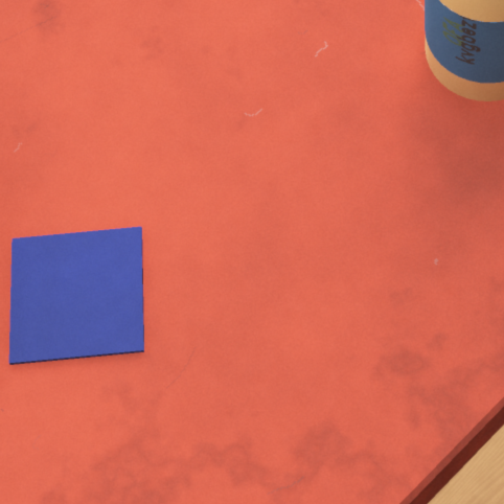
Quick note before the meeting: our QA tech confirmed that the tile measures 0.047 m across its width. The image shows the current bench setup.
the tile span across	0.047 m
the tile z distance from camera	0.595 m
